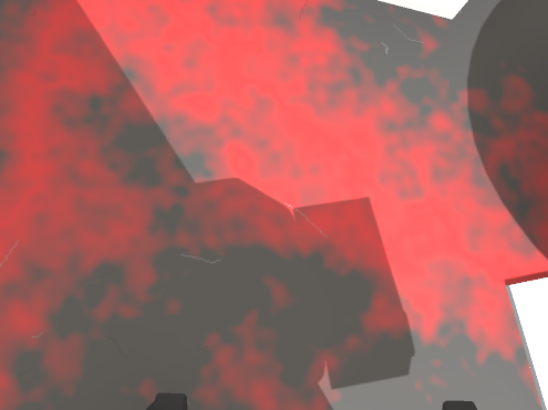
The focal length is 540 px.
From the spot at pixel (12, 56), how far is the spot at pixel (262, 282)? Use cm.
10.7 cm or so.
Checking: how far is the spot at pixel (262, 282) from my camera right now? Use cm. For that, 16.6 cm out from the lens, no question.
16.6 cm from the camera.
